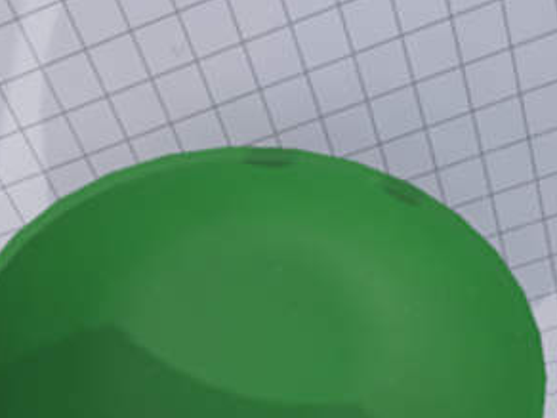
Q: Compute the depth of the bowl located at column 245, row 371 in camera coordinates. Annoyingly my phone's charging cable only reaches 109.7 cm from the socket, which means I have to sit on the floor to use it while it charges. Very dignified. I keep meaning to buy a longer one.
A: 20 cm from the camera.
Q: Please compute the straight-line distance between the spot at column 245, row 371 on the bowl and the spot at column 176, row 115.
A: 8.3 cm
